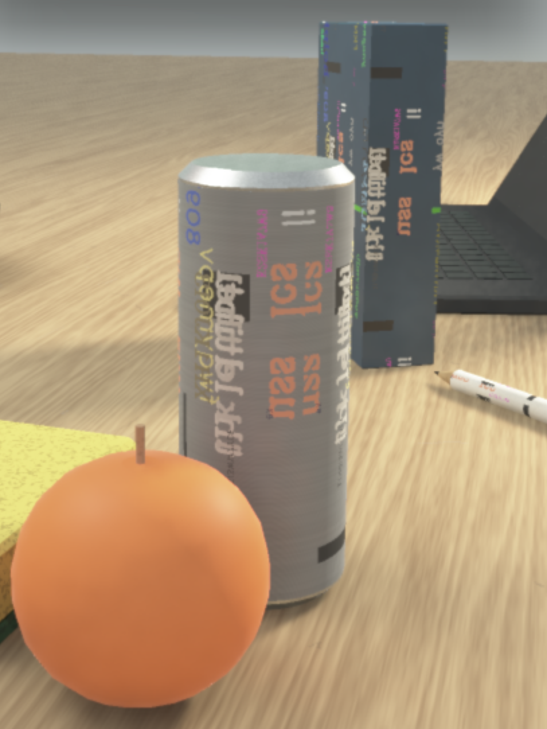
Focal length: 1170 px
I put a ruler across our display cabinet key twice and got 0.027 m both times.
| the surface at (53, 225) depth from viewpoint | 0.987 m |
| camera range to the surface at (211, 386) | 0.344 m |
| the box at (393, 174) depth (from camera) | 0.576 m |
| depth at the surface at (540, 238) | 0.855 m |
